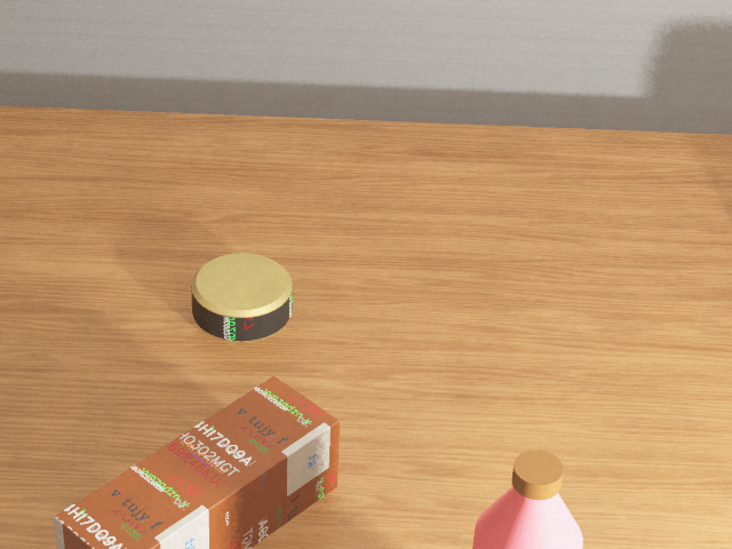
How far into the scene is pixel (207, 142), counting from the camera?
1.648 m
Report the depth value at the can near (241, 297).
1.409 m
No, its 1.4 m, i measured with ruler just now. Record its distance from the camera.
1.4 m
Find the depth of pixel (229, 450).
1.211 m
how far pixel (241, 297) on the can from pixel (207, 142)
0.284 m
